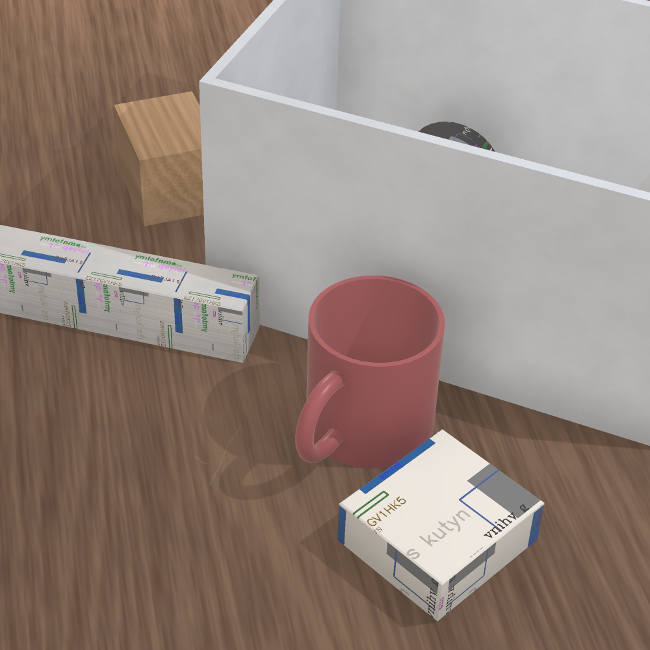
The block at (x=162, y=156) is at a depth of 0.977m.
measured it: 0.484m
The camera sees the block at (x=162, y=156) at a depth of 0.484m.
